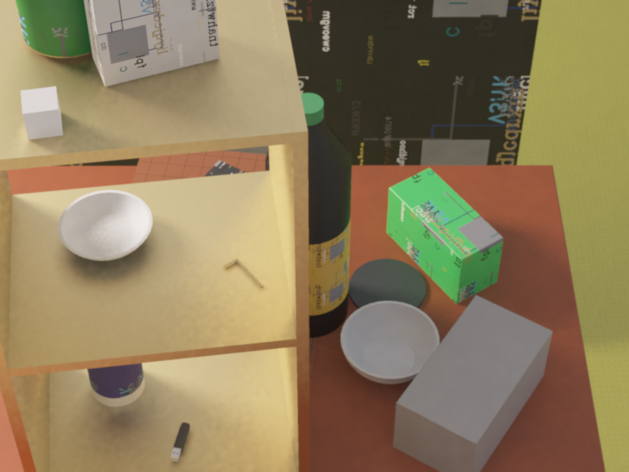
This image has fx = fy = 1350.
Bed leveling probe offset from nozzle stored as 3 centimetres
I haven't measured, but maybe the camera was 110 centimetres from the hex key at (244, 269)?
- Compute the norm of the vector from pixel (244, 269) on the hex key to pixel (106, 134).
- 27 centimetres
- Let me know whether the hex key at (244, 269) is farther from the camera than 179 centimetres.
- no
